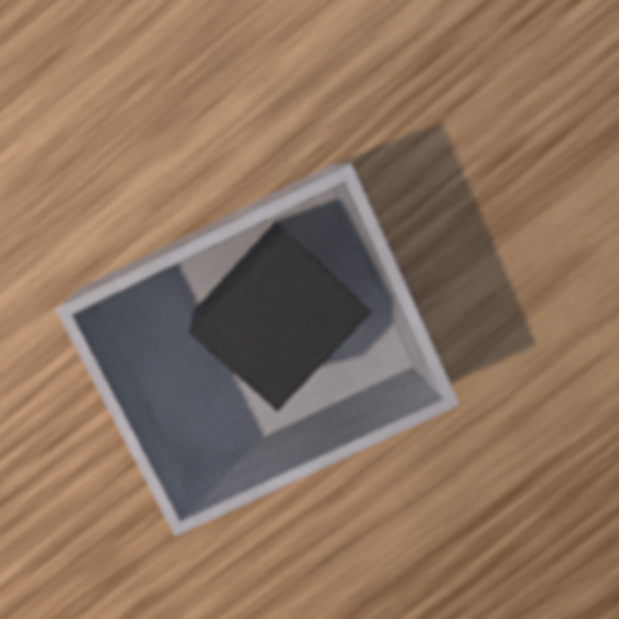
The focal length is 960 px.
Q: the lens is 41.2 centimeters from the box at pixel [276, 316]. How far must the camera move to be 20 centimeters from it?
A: 21.2 centimeters
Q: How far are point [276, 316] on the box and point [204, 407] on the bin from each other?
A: about 9.5 centimeters
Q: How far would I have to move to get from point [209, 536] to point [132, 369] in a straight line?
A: about 9.9 centimeters
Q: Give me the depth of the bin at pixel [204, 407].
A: about 48.5 centimeters
